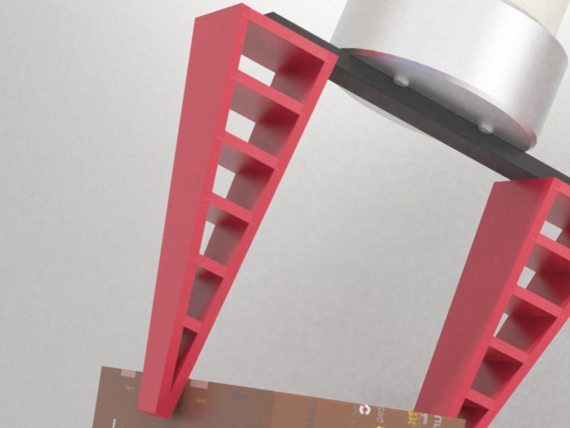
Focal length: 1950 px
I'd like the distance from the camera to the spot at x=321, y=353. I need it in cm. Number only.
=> 85.8
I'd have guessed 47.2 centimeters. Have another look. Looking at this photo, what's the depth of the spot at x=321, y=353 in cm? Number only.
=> 85.8
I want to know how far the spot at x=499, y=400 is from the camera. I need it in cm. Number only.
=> 63.4
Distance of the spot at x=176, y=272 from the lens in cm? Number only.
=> 59.9
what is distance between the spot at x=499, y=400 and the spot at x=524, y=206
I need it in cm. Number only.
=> 6.5
